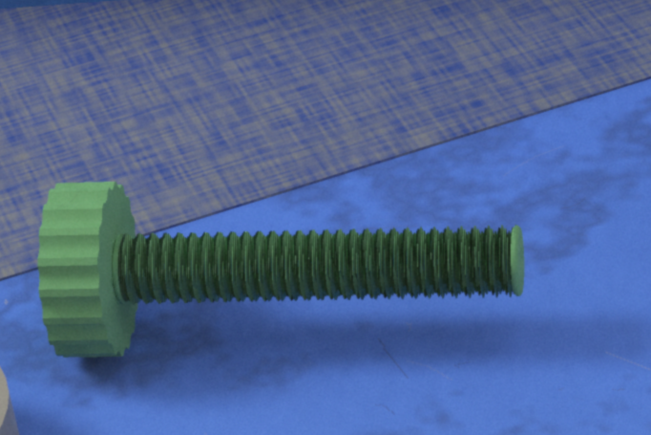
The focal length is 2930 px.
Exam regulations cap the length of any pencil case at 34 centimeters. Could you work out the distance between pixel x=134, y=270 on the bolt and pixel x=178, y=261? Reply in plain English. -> It's about 1 centimeter.
